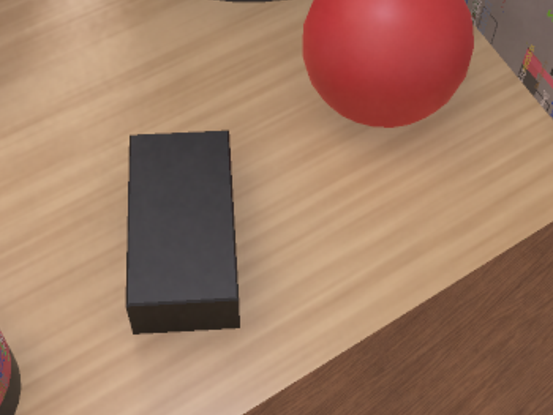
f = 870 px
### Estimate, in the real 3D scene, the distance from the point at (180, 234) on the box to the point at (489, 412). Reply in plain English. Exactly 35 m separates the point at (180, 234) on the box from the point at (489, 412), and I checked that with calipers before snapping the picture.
Roughly 0.729 m. The 35 m figure must have the wrong number or unit.

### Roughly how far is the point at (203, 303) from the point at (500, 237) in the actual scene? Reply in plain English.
It's about 0.122 m.

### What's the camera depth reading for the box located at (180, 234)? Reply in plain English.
Roughly 0.312 m from the viewpoint.

